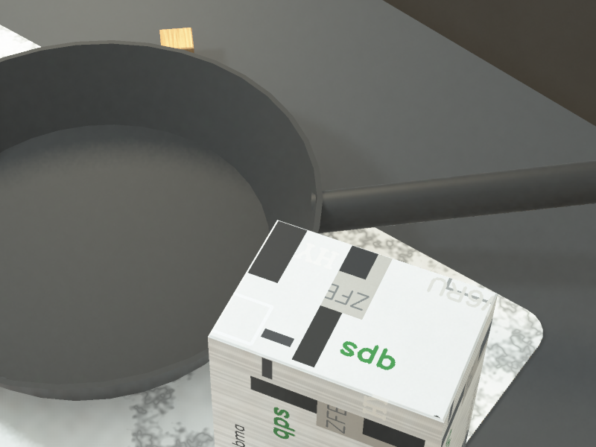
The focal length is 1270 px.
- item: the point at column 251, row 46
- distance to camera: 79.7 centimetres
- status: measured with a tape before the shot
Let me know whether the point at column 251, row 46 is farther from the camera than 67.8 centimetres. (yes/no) yes
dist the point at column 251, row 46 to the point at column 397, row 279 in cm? I get 36 centimetres.
